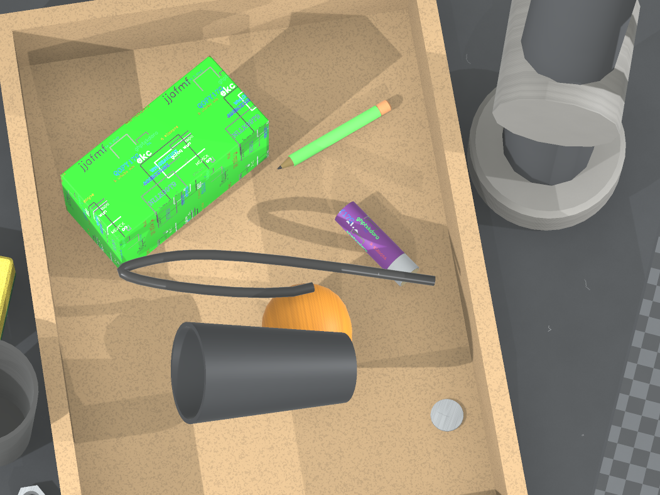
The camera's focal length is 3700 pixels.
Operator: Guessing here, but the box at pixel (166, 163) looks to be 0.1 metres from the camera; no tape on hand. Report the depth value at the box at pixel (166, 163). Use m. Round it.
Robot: 2.5 metres or so.
